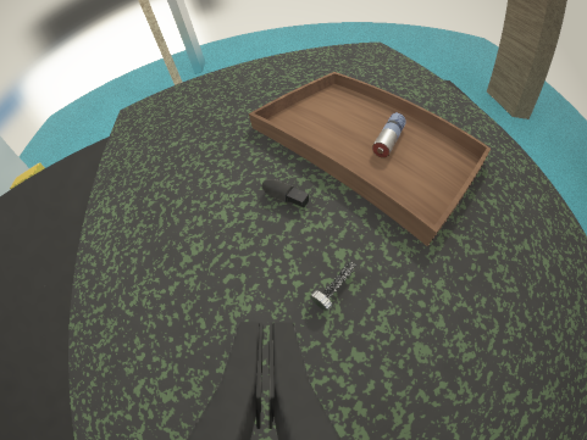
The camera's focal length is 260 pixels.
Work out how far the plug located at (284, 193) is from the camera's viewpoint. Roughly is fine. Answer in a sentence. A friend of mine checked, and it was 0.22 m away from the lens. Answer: The plug located at (284, 193) sits 0.22 m from the camera.
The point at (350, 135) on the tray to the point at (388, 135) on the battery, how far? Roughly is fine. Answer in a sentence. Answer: Between the point at (350, 135) on the tray and the point at (388, 135) on the battery, the distance is 0.05 m.
